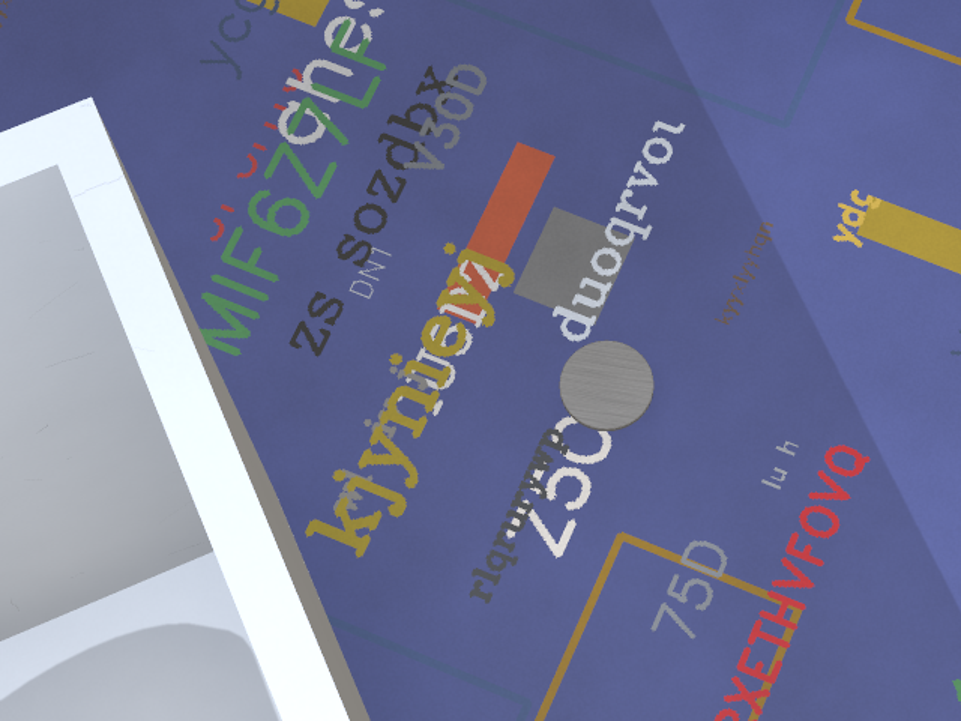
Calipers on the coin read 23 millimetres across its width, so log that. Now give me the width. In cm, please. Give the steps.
True size: about 2.3 cm, as given
There's nothing to calculate: the width is 2.3 cm.
